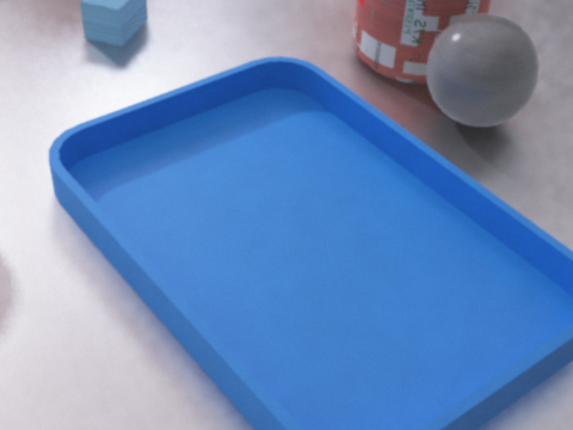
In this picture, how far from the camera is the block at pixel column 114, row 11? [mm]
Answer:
The block at pixel column 114, row 11 sits about 586 millimeters away.
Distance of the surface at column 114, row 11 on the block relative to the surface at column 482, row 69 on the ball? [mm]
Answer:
About 240 millimeters apart.
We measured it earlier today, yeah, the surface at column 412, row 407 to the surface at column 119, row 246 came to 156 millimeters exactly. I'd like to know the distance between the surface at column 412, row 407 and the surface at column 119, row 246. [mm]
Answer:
According to the information above, 156 millimeters.
